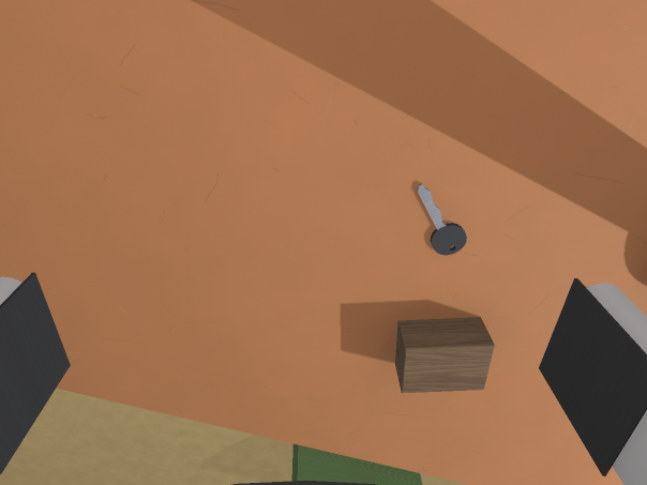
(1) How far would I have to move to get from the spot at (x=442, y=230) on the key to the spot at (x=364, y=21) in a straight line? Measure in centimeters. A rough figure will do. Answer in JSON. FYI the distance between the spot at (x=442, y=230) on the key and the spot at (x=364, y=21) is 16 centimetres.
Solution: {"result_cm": 16}
